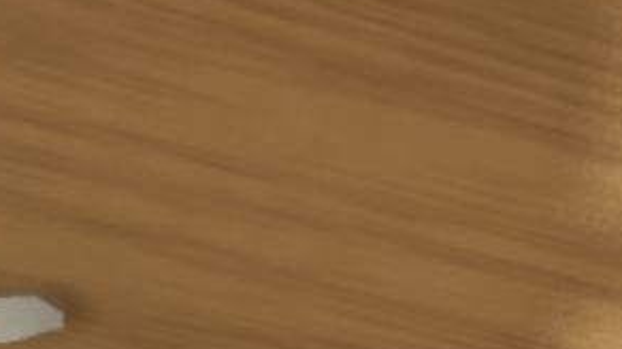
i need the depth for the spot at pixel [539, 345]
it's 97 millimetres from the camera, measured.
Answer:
97 millimetres from the camera.
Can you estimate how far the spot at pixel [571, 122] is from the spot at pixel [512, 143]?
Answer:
It comes to 6 millimetres.
